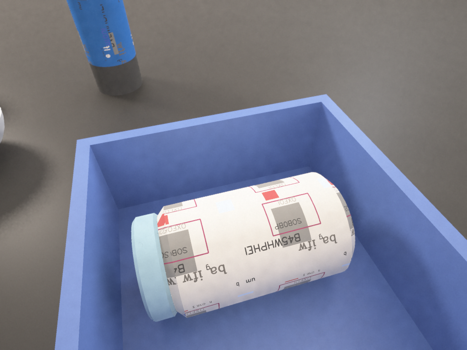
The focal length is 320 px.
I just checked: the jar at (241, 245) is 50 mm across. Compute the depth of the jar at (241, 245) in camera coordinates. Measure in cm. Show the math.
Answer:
True size = 5.0 cm (given)
Edge pixels: (231, 191), (255, 297)
Apparent size = √((255 - 231)² + (297 - 191)²) = 109 px
Distance = focal length × true size / apparent size = 320 × 5.0 / 109 = 14.7 cm
